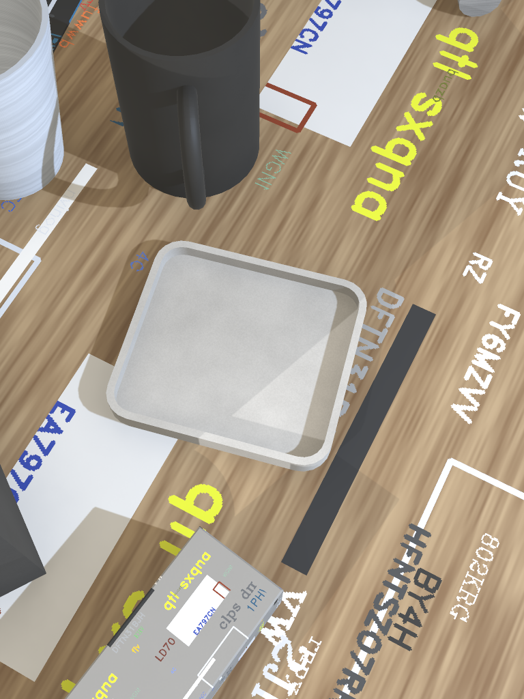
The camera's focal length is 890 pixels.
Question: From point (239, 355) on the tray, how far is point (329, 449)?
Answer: about 7.1 centimetres

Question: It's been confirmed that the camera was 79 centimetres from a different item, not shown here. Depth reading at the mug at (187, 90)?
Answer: about 42 centimetres

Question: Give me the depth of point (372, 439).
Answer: about 45.2 centimetres

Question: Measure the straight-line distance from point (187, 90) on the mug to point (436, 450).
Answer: about 21.6 centimetres

